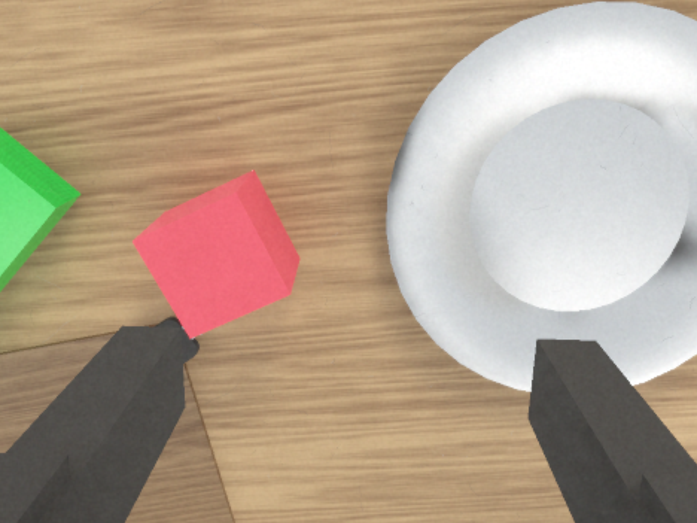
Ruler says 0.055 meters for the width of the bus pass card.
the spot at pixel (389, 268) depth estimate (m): 0.28
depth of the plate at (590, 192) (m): 0.264
